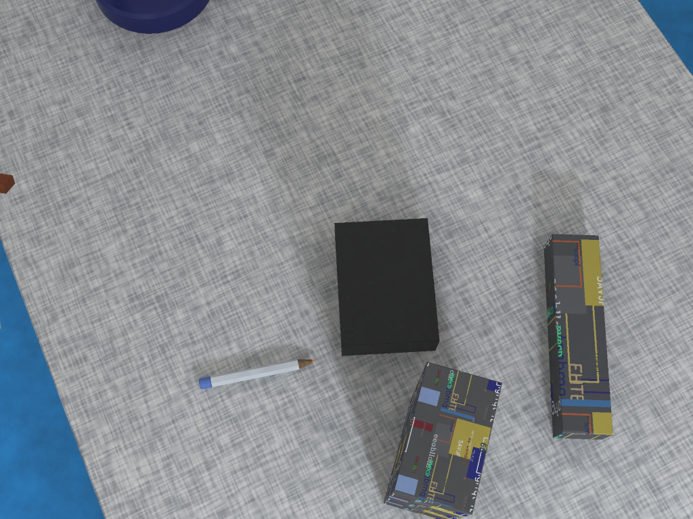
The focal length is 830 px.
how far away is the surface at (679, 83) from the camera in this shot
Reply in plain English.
The depth at the surface at (679, 83) is 36.2 inches.
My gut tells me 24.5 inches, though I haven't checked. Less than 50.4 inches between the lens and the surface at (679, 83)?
Yes
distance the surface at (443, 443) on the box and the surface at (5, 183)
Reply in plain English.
Between the surface at (443, 443) on the box and the surface at (5, 183), the distance is 14.4 inches.
